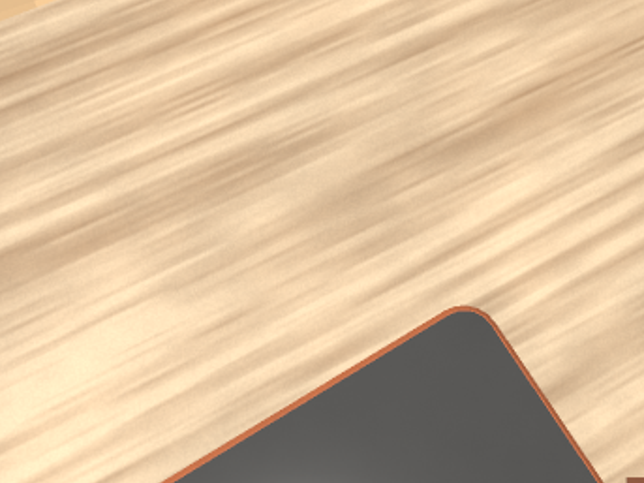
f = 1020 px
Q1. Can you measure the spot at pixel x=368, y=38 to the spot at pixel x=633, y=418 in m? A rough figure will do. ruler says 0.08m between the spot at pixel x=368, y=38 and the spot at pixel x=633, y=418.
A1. 0.08

